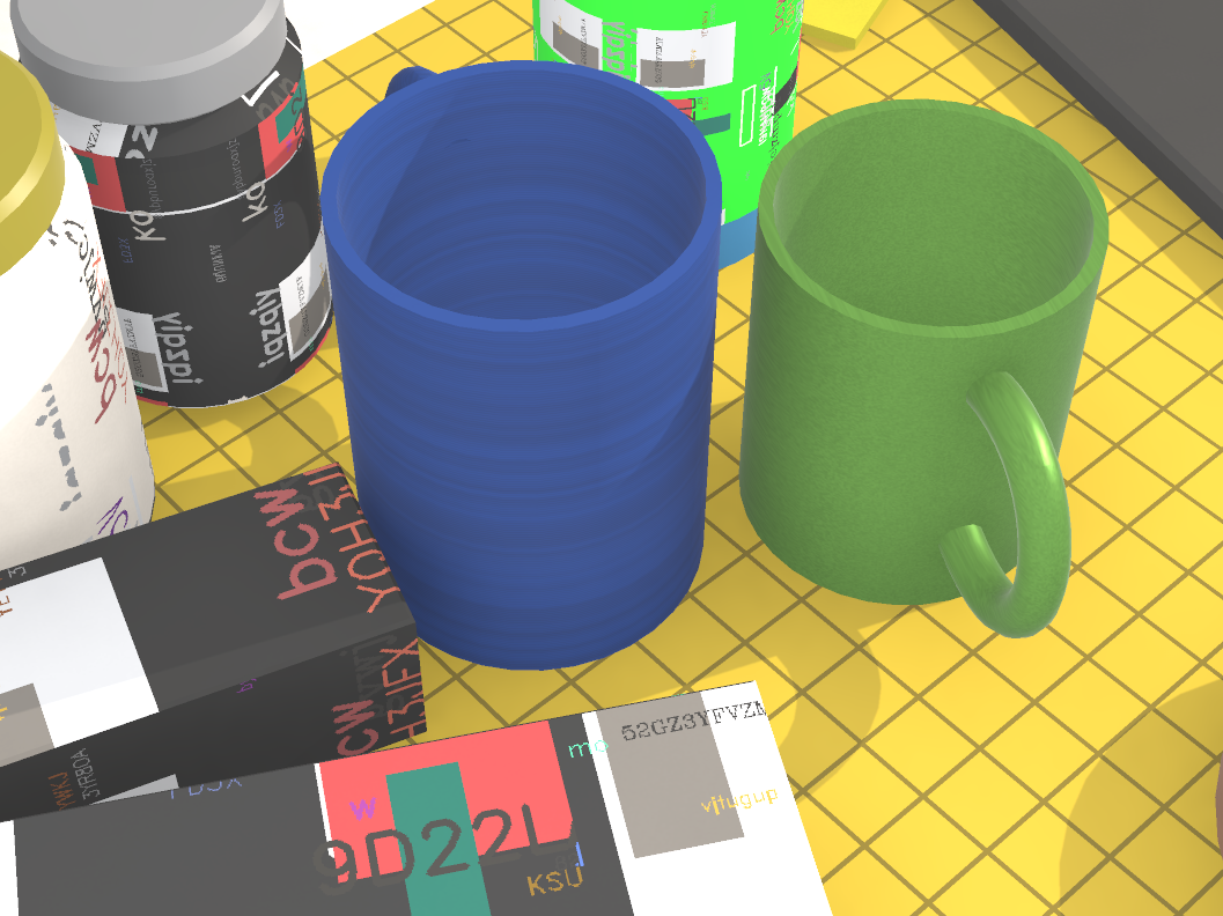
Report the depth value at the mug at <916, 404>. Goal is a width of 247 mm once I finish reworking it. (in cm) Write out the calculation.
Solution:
Actual span ≈ 6.6 cm
Edges: (747, 342), (1075, 380)
Apparent span = √((1075 − 747)² + (380 − 342)²) = 330 px
Focal length ≈ 2220 px
Distance = focal length × actual span / apparent span = 2220 × 6.6 / 330 = 44.4 cm
